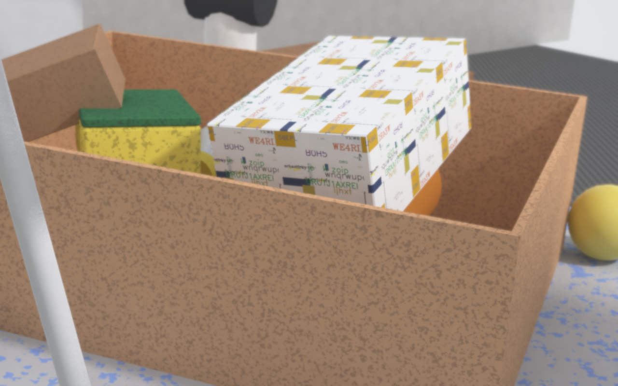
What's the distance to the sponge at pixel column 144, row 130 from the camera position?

24.1 in

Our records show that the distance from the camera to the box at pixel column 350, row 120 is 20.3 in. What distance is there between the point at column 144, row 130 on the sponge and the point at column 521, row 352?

10 in

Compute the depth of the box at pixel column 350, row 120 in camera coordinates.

20.3 in

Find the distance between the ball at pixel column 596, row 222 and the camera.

27.4 in

